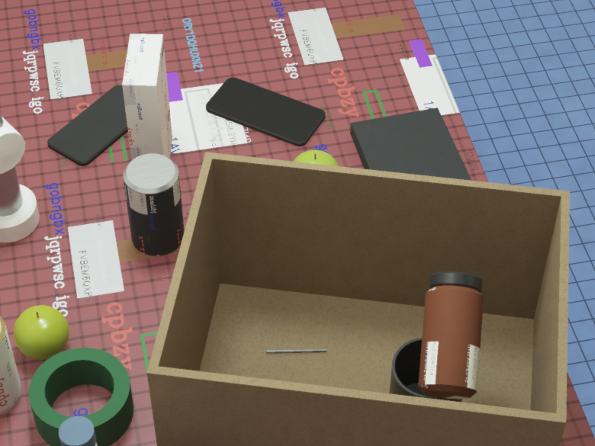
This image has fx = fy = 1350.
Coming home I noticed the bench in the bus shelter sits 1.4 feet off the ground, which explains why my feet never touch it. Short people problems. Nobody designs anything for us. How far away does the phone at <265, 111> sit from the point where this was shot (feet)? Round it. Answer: approx. 6 feet
